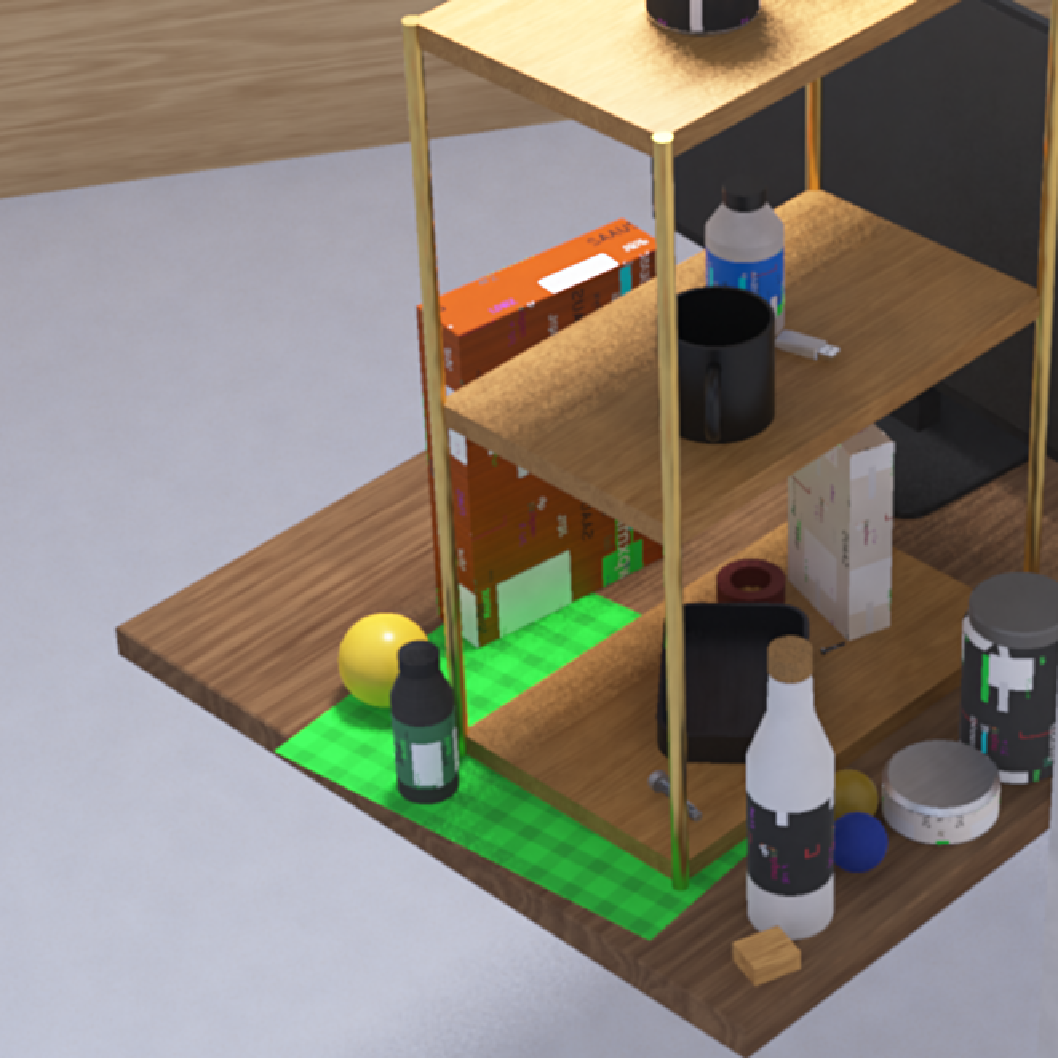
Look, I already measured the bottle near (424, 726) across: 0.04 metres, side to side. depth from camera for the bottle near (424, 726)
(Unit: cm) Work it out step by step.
Actual size ≈ 4.0 cm (your figure)
Edges: (391, 725), (453, 720)
Apparent size = √((453 - 391)² + (725 - 720)²) = 62 px
Focal length ≈ 3650 px
Distance = focal length · actual size / apparent size = 3650 · 4.0 / 62 = 235.5 cm
